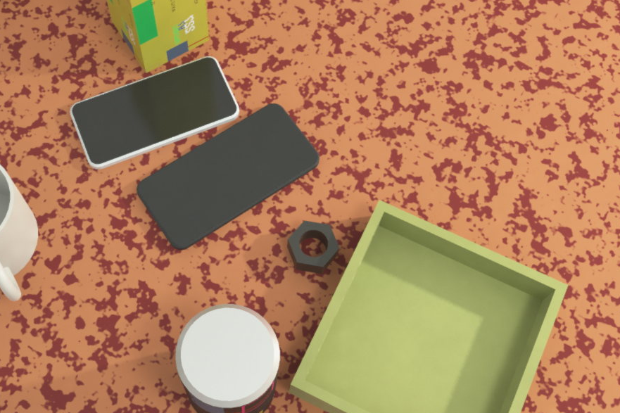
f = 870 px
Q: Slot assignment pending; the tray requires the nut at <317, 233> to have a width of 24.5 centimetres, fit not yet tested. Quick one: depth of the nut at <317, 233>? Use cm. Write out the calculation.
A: Real size ~ 4.3 cm
Edges: (288, 242), (338, 251)
Size in the image = sqrt((338 - 288)**2 + (251 - 242)**2) = 51 px
Depth = focal length * real size / size in the image = 870 * 4.3 / 51 = 73.4 cm
